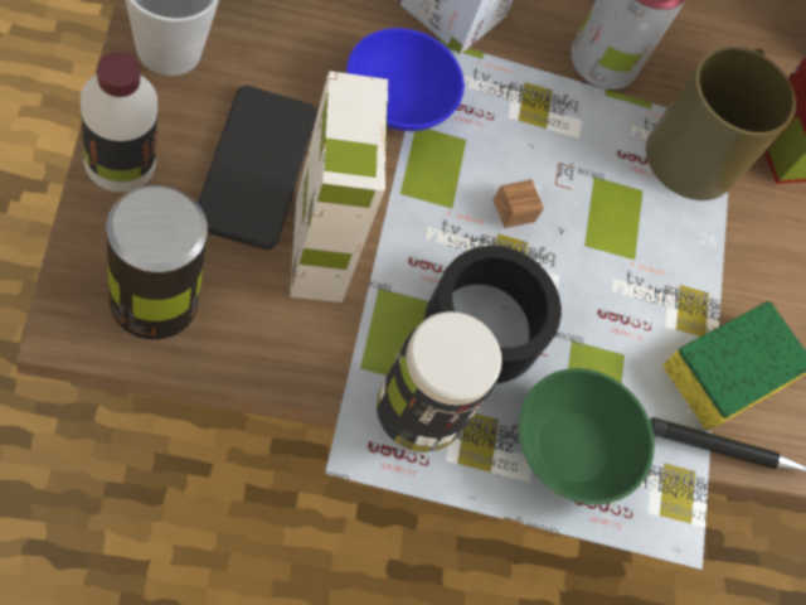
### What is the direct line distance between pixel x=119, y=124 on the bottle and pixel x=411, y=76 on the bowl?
0.287 metres

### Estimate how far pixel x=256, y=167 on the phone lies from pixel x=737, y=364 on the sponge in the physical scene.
0.417 metres

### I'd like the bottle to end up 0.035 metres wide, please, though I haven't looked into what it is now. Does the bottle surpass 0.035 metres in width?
yep

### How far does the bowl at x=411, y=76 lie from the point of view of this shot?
1.012 metres

